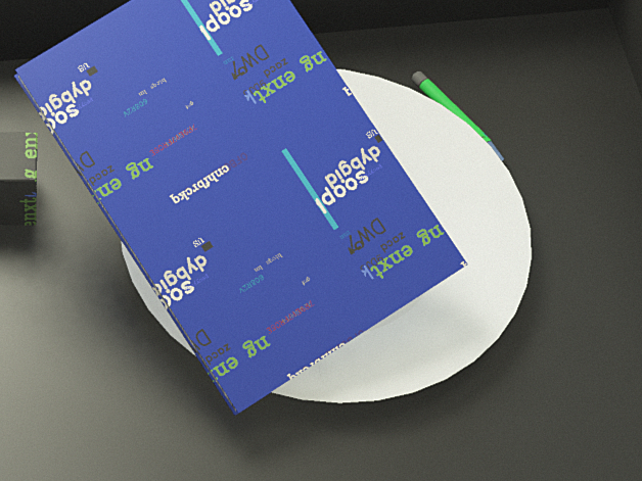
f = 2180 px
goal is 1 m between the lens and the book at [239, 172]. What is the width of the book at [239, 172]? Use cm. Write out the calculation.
Distance from the camera ≈ 122.7 cm
Opposite edges: (123, 244), (353, 95)
Span in the image = √((353 - 123)² + (244 - 95)²) = 274 px
Real span = distance from the camera × span in the image / focal length = 122.7 × 274 / 2180 = 15.4 cm
